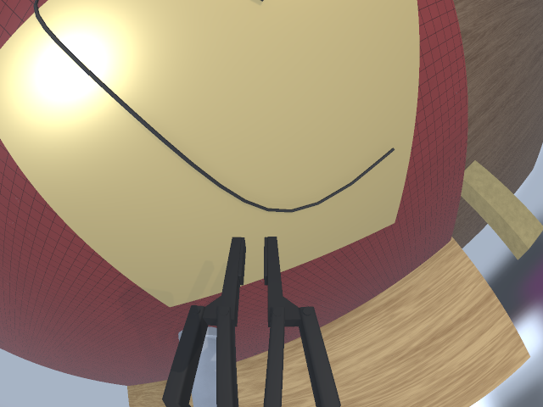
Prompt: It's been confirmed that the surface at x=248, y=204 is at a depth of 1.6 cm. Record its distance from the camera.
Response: About 21 cm, going by the photo. Is 1.6 cm a typo?

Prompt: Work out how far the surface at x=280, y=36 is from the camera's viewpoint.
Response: 12.2 cm

